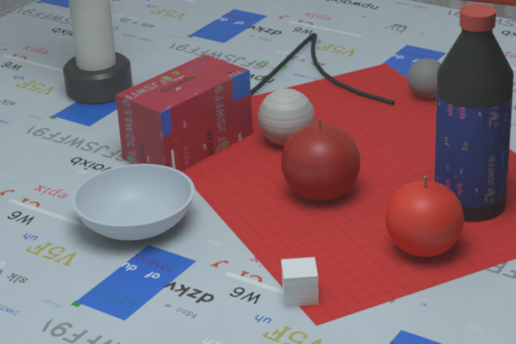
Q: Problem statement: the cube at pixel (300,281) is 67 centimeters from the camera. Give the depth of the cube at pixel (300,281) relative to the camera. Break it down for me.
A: Distance from the camera ≈ 67.0 cm (from the question)
So the depth is 67.0 cm.
